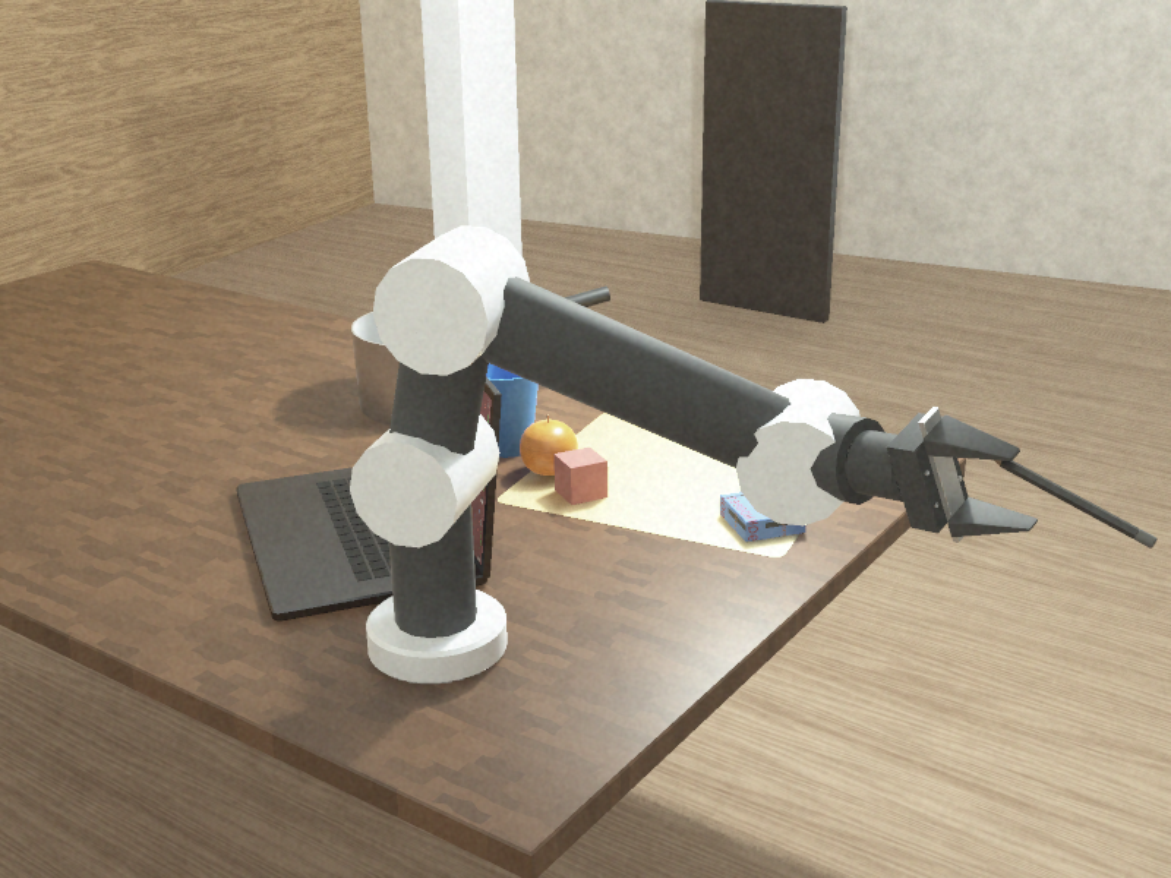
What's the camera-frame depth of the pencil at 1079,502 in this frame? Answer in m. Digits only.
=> 1.061
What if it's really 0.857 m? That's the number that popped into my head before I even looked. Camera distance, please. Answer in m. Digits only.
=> 1.061
